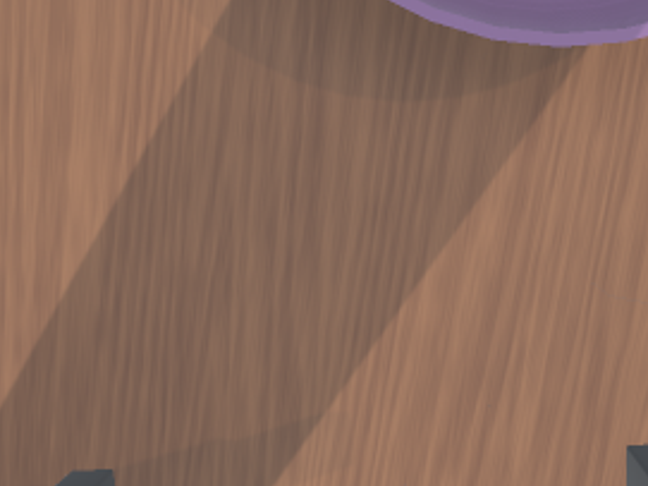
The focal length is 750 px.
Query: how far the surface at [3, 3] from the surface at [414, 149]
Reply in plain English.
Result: roughly 125mm
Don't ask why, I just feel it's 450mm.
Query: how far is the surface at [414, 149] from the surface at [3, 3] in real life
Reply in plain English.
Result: Approximately 125mm.
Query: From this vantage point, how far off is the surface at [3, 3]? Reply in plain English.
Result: It's roughly 233mm from the lens.
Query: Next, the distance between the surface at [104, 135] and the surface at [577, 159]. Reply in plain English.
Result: 142mm
